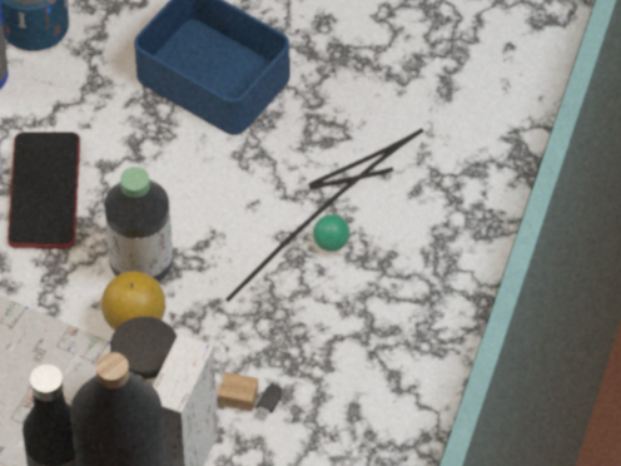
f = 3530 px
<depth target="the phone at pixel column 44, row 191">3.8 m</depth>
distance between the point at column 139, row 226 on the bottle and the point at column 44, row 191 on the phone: 0.19 m
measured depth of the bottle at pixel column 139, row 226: 3.65 m
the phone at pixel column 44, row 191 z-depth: 3.8 m
